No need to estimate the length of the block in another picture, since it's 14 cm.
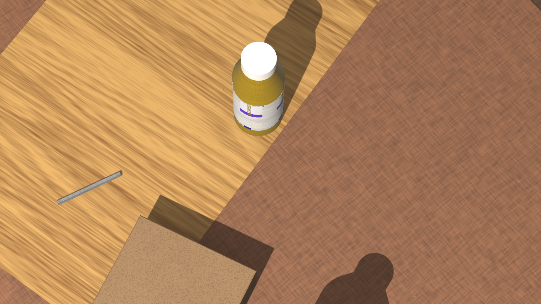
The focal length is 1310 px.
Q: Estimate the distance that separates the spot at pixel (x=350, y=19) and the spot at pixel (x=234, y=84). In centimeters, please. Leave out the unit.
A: 17.6
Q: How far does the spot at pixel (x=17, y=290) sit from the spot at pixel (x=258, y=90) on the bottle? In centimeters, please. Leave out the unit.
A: 28
